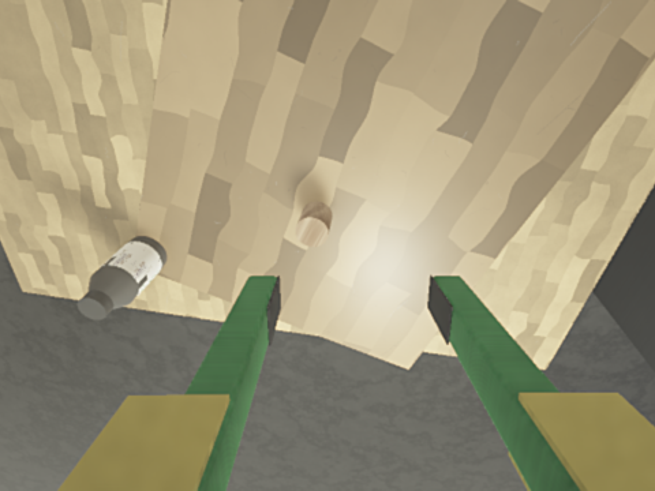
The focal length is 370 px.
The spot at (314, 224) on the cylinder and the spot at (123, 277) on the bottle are 217mm apart.
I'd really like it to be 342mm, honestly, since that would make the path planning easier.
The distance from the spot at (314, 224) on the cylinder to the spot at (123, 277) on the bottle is 217mm.
